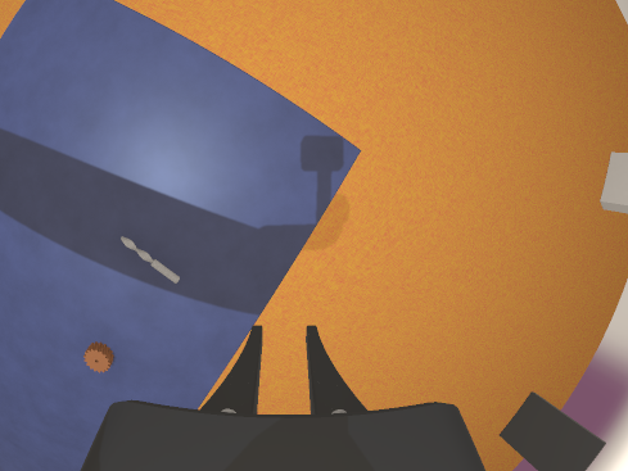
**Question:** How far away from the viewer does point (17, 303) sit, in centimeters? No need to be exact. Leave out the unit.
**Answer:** 34

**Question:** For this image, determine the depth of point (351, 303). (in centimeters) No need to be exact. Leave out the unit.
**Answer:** 138

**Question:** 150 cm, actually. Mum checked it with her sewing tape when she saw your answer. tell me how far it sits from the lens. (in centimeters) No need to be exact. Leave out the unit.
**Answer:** 150

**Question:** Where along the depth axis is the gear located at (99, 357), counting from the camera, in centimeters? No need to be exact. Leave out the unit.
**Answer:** 41

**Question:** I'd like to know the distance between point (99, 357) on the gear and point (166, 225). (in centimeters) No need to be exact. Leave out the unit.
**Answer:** 26

